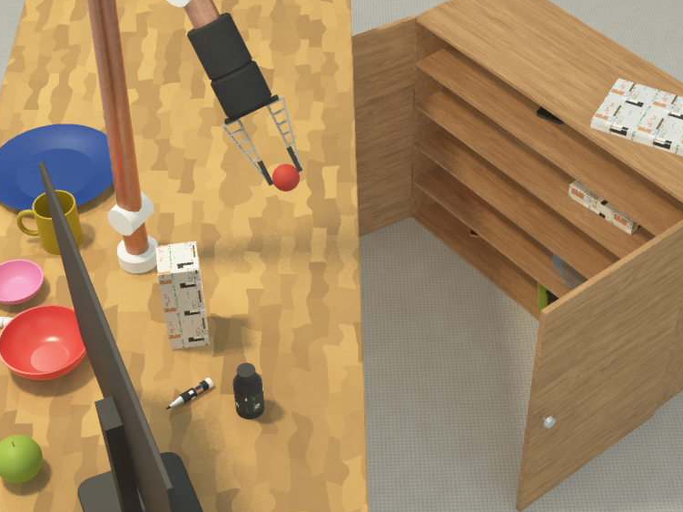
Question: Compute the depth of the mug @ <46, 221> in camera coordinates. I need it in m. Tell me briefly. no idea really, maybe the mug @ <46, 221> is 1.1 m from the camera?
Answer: Close to 2.36 m.

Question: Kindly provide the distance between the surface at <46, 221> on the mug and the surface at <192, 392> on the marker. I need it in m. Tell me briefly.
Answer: Estimated: 0.45 m.

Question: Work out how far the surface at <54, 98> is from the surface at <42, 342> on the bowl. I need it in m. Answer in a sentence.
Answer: It comes to 0.69 m.

